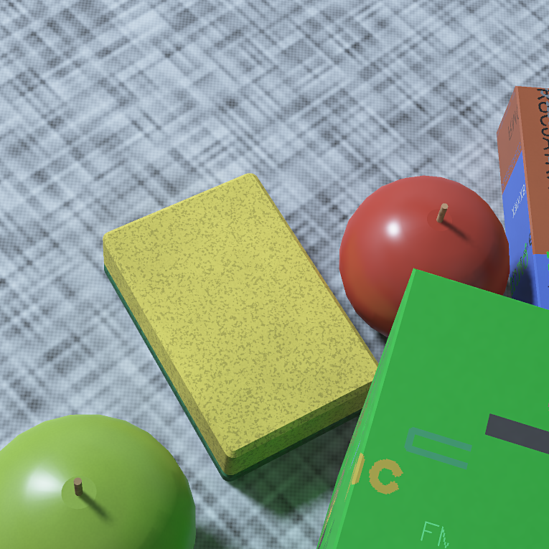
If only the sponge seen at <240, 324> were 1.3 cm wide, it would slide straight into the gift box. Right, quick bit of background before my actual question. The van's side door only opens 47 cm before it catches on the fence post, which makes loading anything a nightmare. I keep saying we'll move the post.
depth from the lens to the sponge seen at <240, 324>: 51.1 cm
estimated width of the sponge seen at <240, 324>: 7.3 cm
